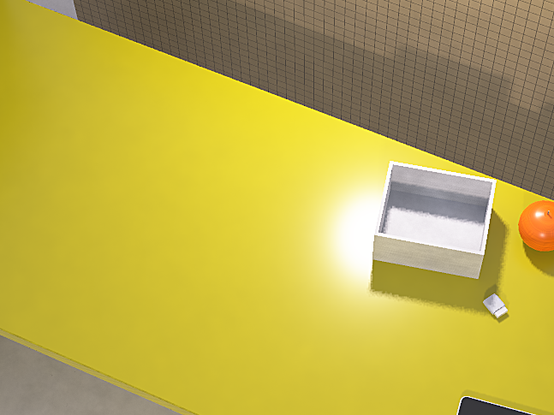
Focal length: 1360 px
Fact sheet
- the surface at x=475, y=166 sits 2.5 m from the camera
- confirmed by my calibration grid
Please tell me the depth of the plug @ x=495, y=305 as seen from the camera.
Depth: 2 m.
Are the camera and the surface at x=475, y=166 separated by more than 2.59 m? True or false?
false
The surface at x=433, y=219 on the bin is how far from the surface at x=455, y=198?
I get 0.05 m.
